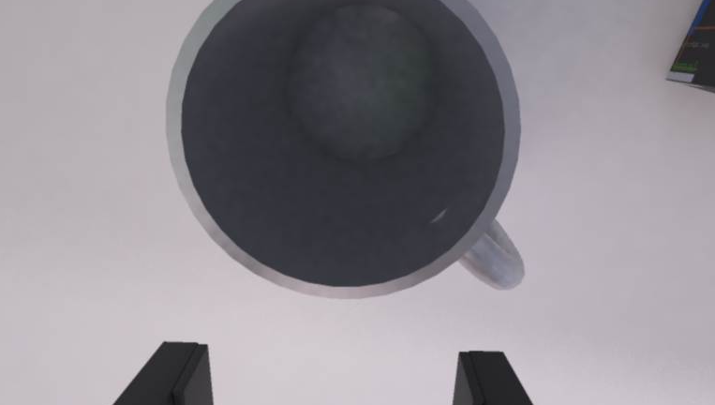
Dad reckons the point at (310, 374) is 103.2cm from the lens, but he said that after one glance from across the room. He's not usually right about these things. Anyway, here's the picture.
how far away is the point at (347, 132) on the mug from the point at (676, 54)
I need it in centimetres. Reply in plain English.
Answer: The direct distance between the point at (347, 132) on the mug and the point at (676, 54) works out to 13.6cm.
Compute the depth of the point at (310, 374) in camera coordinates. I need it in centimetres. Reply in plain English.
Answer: The point at (310, 374) is at a depth of 24.5cm.
